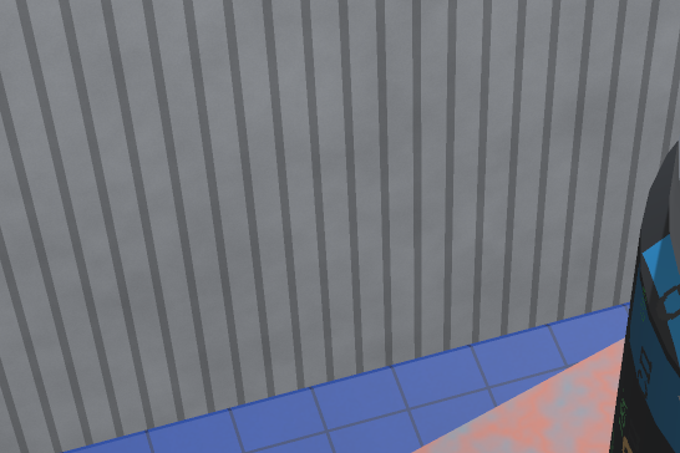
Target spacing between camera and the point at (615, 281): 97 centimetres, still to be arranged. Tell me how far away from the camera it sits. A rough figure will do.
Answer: About 102 centimetres.
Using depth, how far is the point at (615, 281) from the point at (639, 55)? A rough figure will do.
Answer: The distance is about 17 centimetres.
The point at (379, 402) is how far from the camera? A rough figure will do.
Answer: It's 36 centimetres away.
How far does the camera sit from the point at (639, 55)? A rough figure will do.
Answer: 89 centimetres, roughly.
